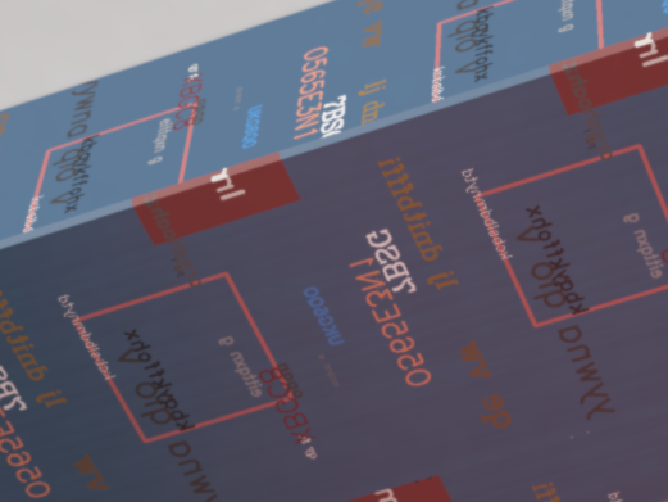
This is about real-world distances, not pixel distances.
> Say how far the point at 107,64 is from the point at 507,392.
67 inches
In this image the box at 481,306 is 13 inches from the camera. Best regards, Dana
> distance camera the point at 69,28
81 inches
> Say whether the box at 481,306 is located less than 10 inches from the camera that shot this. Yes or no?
no
